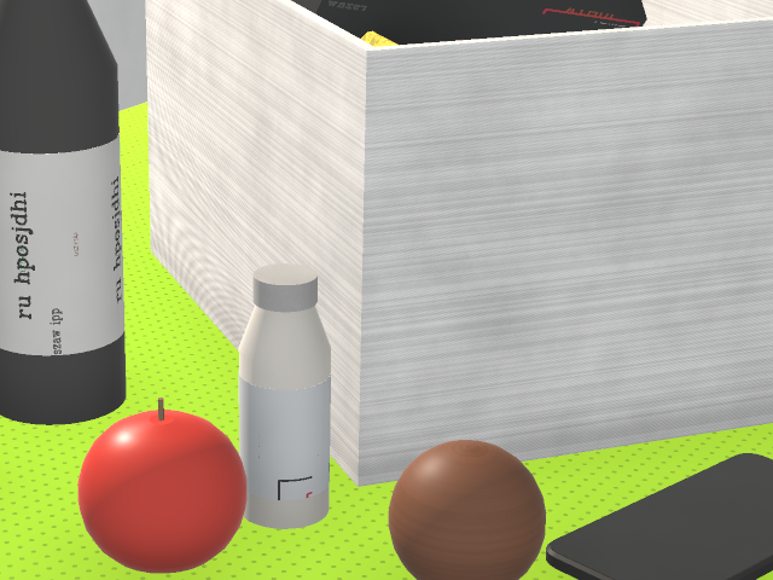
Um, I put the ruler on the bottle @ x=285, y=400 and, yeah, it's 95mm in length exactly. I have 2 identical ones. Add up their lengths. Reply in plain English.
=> That comes to 190mm.
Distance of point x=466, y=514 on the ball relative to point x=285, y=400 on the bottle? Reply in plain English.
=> 87mm
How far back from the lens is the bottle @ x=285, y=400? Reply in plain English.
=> The camera is 650mm from the bottle @ x=285, y=400.
